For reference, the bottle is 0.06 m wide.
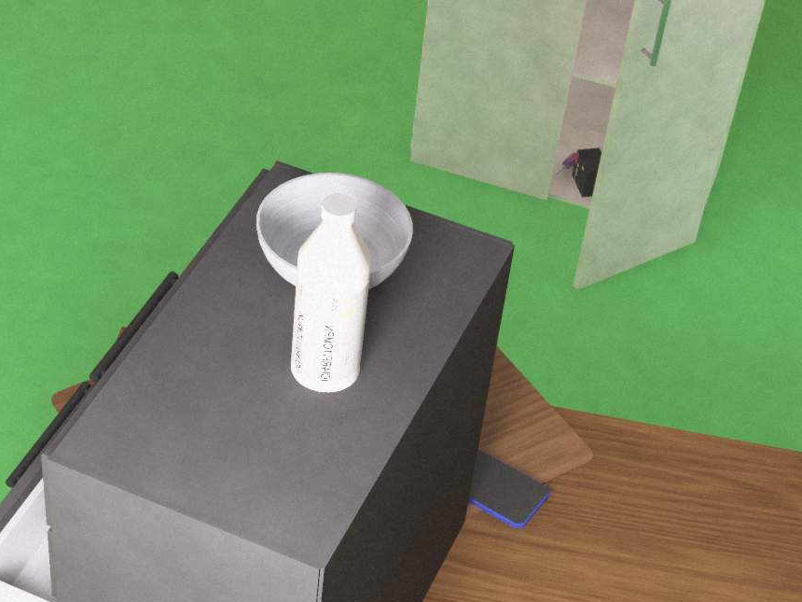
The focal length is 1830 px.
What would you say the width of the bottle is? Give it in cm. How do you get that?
True span ≈ 6.0 cm (from the question)
No estimate is needed, so the answer is 6.0 cm.
